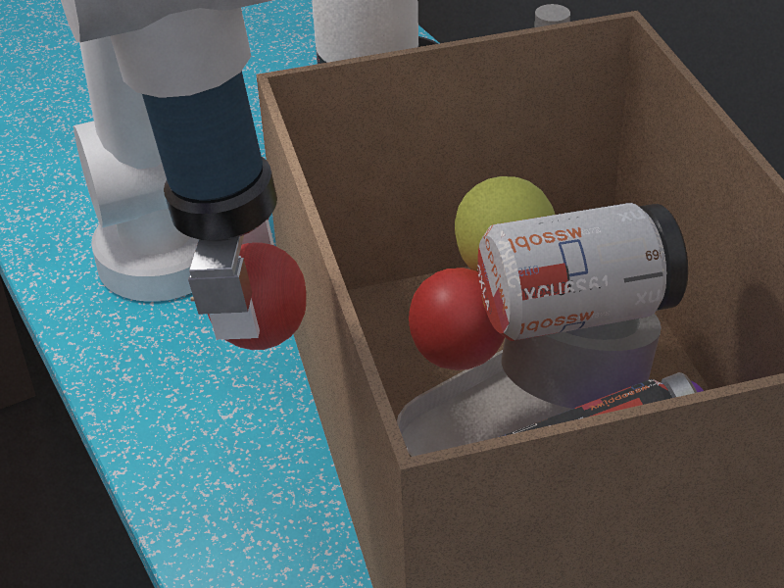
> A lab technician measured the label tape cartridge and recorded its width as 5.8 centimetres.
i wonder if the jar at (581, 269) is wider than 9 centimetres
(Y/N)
N
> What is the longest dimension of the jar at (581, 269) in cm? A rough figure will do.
Roughly 13 centimetres
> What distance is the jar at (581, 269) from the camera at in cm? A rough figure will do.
Roughly 80 centimetres
